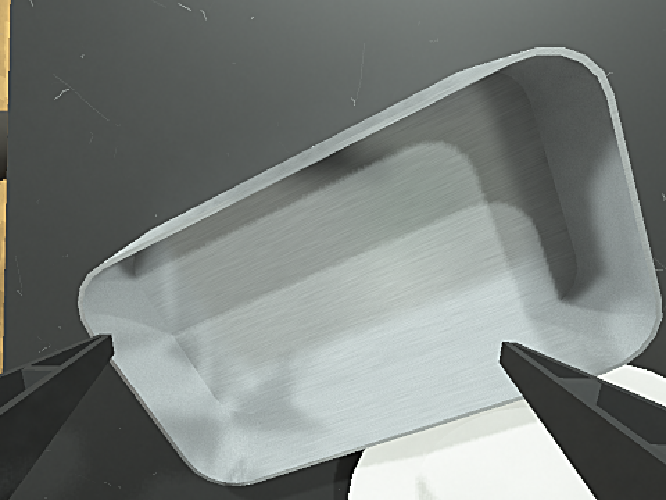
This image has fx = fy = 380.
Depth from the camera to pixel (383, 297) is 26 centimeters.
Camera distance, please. 26 centimeters
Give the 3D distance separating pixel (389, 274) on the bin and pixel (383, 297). 1.7 centimeters
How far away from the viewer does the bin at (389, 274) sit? 25.4 centimeters
